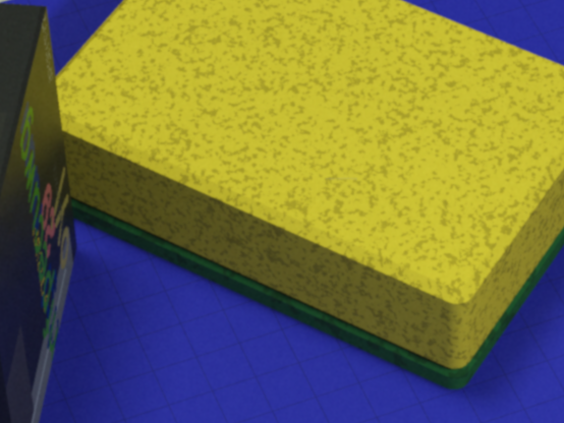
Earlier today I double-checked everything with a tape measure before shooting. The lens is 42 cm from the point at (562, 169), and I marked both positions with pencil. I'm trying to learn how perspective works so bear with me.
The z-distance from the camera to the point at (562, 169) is 42 cm.
